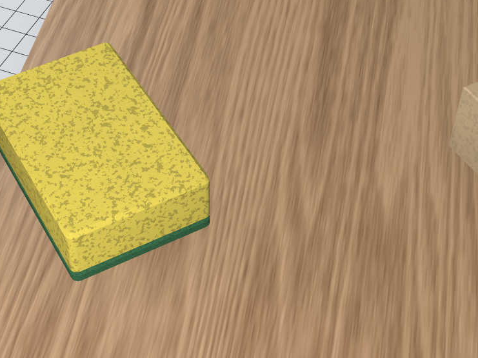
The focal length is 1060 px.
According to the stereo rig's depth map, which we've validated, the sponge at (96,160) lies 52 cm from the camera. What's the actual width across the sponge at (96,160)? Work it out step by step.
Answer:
Depth = 52.0 cm (from the question)
Edges: (25, 196), (164, 116)
Size in the image = sqrt((164 - 25)^2 + (196 - 116)^2) = 160 px
Actual size = depth * size in the image / focal length = 52.0 * 160 / 1060 = 7.8 cm
